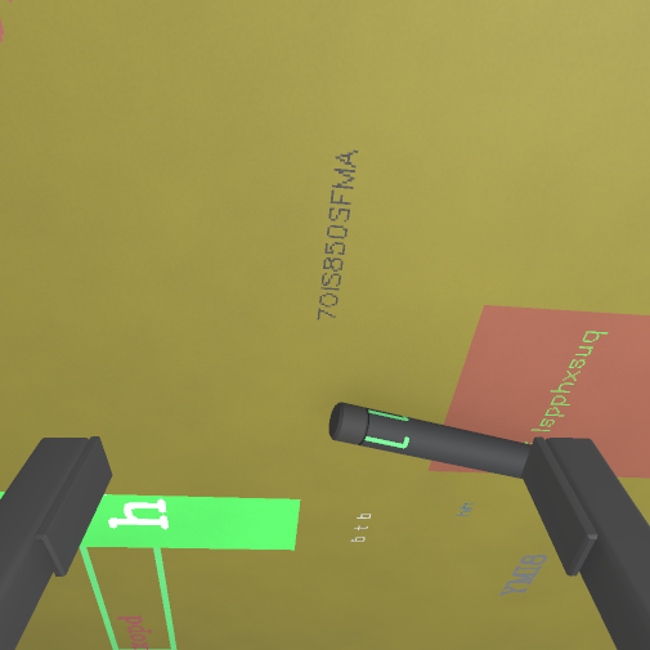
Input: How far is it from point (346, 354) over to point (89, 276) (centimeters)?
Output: Approximately 8cm.
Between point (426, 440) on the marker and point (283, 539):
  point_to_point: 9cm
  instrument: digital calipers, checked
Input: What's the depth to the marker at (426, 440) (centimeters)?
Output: The depth is 16cm.
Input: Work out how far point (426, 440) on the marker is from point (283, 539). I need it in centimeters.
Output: 9cm, going by the figure you gave.
